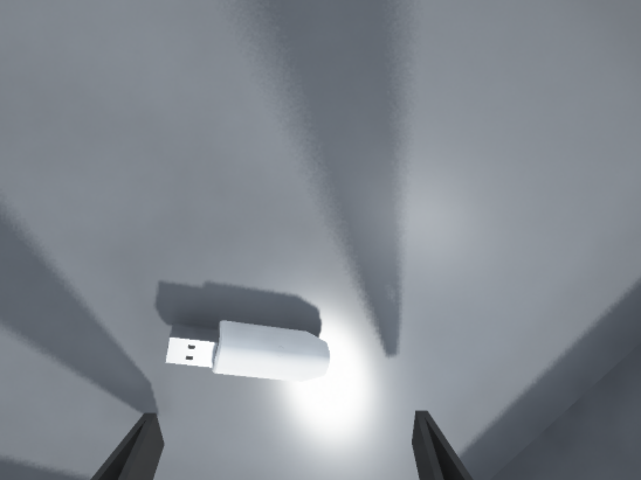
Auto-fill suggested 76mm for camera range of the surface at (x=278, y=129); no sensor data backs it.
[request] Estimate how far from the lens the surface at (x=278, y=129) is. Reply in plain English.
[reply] 96mm.
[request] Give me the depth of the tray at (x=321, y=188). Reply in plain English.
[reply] 104mm.
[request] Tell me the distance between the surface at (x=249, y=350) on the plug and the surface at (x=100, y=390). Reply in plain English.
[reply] ~48mm
